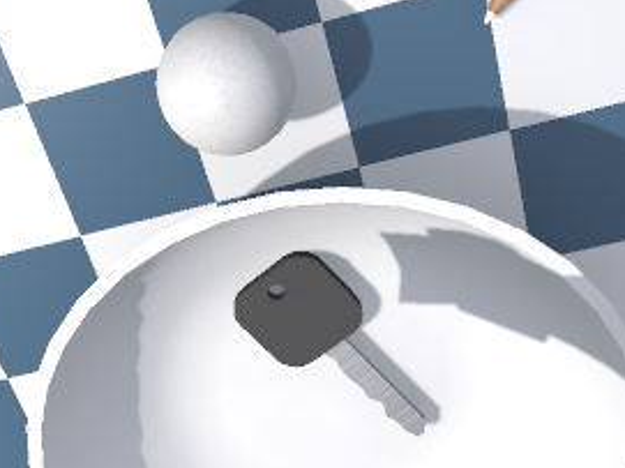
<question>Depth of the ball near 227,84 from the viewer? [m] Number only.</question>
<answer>0.164</answer>
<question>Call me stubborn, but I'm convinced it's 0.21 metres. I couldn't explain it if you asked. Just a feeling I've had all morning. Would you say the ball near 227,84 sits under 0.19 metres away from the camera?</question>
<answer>yes</answer>
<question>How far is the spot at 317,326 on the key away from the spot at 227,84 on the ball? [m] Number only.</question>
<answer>0.067</answer>
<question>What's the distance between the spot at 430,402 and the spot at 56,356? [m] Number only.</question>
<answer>0.093</answer>
